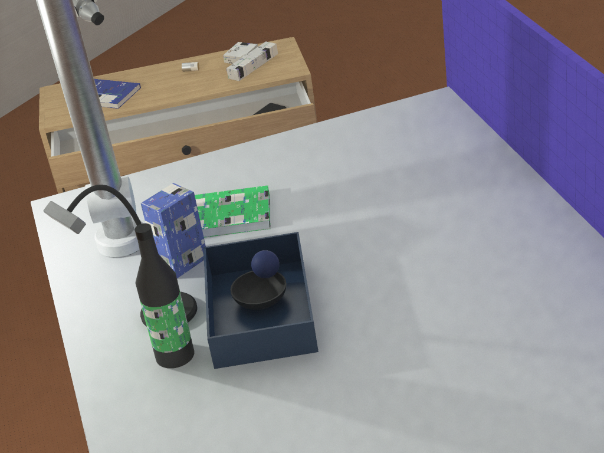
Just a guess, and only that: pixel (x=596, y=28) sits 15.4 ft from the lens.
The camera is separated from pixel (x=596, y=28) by 15.5 ft.
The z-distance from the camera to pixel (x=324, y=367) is 6.9 ft.
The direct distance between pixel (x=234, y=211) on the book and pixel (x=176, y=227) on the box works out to 0.7 ft.
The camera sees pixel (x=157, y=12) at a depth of 17.7 ft.
